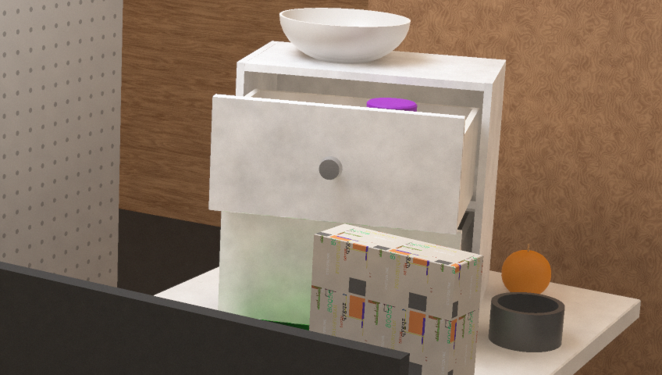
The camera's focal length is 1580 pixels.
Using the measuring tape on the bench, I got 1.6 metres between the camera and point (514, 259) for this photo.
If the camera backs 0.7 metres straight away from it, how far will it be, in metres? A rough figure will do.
That would be 2.3 metres.
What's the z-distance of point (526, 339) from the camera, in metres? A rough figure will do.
That's 1.4 metres.
